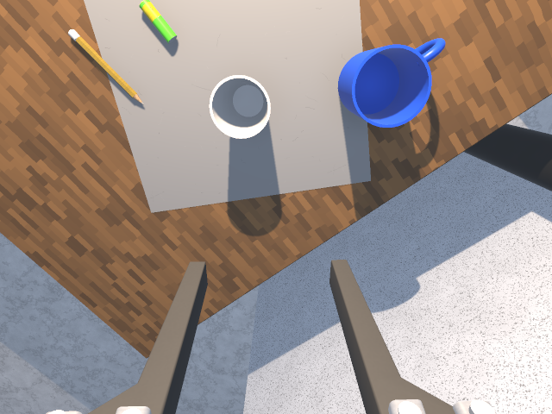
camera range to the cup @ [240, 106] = 45.3 cm
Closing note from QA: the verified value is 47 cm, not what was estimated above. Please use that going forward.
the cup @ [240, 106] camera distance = 47 cm
